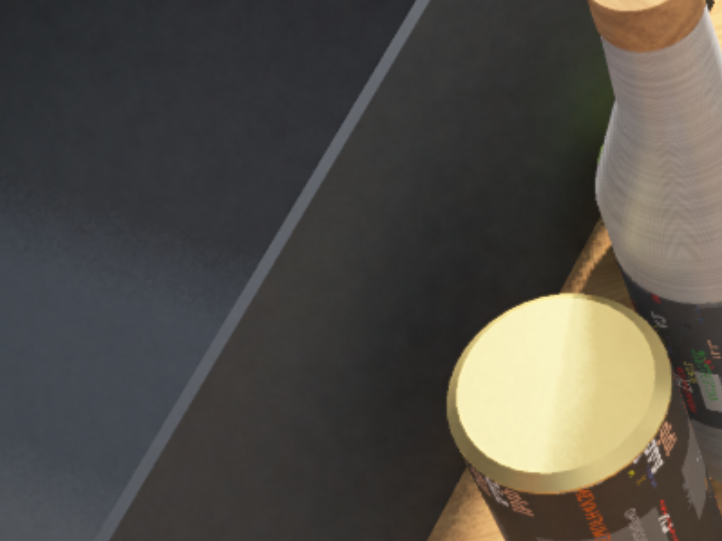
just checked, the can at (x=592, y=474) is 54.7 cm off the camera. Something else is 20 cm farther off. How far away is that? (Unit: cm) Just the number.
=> 74.7
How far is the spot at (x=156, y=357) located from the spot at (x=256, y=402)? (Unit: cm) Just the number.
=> 15.9
